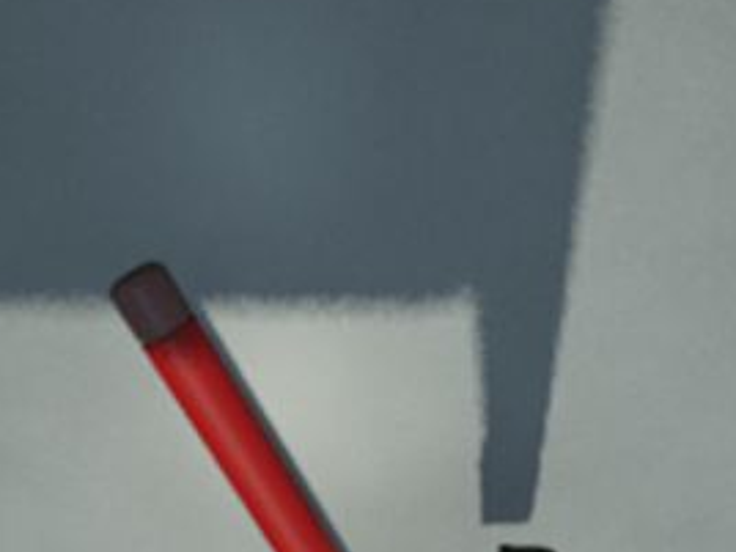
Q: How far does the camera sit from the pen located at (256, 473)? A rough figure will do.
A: 10 cm
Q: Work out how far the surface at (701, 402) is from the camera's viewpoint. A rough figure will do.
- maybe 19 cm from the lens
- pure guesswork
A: 11 cm
